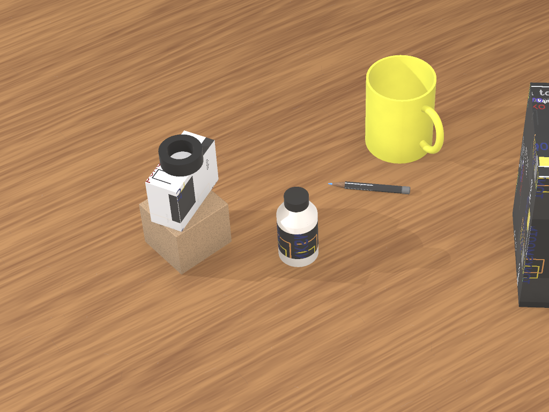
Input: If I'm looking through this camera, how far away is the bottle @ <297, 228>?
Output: ~5.2 feet
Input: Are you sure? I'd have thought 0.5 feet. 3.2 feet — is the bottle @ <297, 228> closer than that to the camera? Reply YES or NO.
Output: NO
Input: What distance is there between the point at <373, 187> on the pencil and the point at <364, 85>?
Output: ~0.7 feet
